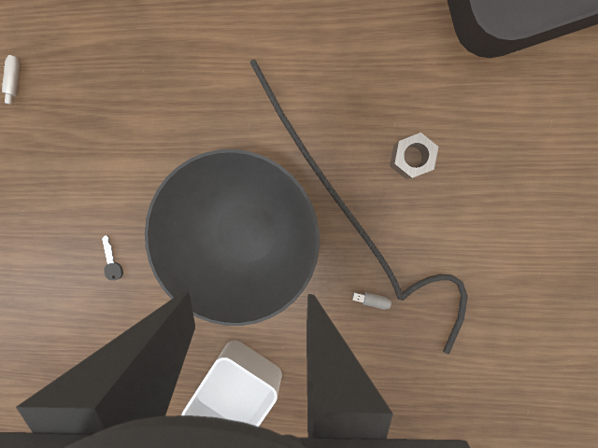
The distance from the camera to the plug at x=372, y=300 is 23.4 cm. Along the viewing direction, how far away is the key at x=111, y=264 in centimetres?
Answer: Approx. 25.5 cm
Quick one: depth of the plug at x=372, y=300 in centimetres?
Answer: 23.4 cm
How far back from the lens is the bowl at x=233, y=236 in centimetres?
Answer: Approx. 24.4 cm
